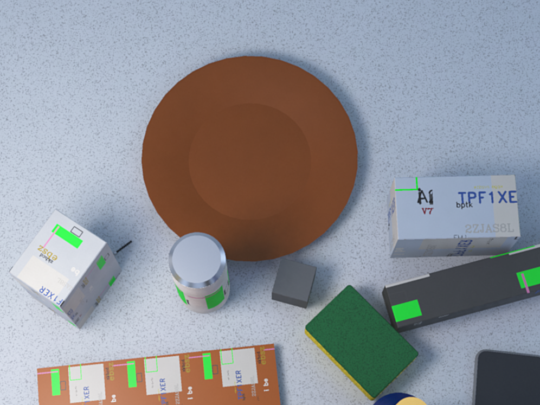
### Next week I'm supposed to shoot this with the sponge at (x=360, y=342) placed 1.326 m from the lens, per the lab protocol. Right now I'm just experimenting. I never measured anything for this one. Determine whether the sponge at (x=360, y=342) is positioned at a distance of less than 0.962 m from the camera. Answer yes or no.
No

